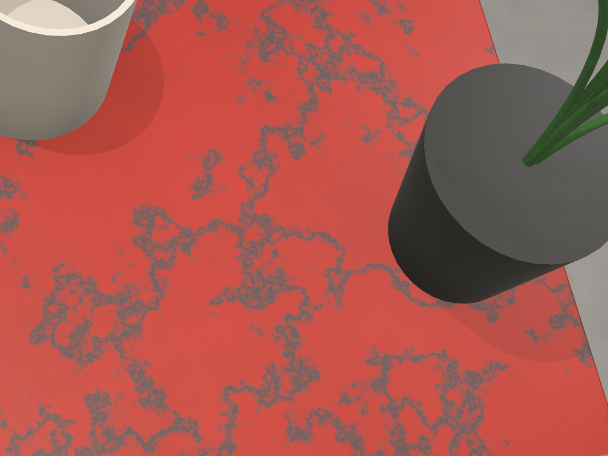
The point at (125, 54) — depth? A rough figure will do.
65 centimetres

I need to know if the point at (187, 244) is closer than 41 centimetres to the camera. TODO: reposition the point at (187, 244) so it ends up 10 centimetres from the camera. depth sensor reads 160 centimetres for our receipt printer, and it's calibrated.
no

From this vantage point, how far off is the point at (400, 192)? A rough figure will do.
63 centimetres

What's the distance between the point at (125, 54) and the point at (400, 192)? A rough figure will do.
14 centimetres

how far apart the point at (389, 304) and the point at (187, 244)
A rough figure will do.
10 centimetres

